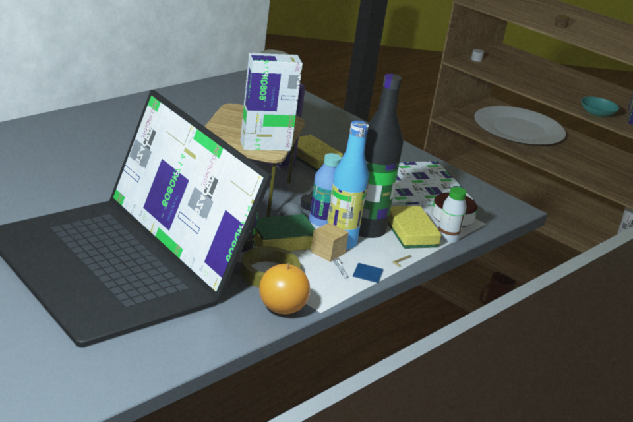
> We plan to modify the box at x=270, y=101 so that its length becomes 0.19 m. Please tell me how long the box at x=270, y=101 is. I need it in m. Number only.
0.17
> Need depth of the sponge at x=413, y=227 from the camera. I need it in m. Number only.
1.79
